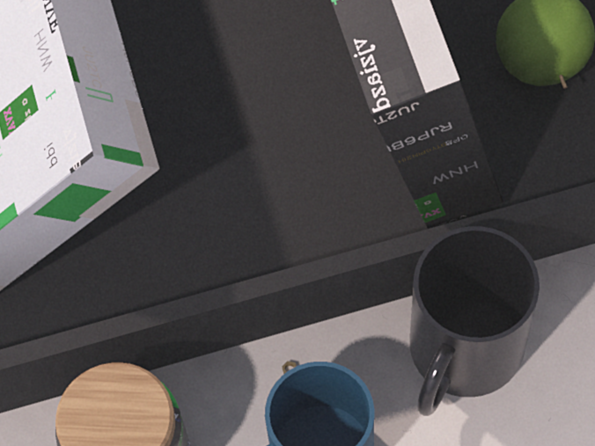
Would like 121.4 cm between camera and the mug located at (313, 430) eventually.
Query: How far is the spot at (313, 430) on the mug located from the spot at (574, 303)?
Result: 20.2 cm
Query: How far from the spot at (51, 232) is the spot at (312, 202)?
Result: 19.6 cm
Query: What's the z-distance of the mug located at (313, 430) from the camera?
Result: 113.2 cm
